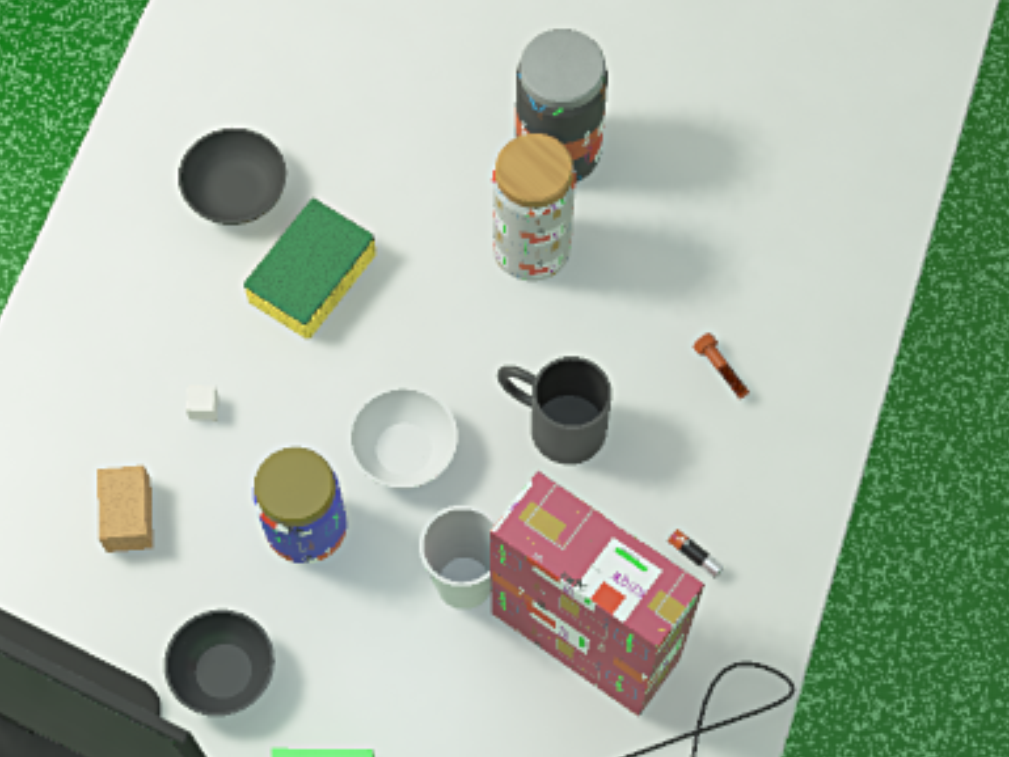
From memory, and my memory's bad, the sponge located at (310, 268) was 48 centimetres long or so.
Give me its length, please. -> The span of the sponge located at (310, 268) along its longest direction is 11 centimetres.
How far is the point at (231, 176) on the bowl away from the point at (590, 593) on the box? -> The vector from the point at (231, 176) on the bowl to the point at (590, 593) on the box has a length of 58 centimetres.
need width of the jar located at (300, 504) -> Measured across, the jar located at (300, 504) comes to 7 centimetres.
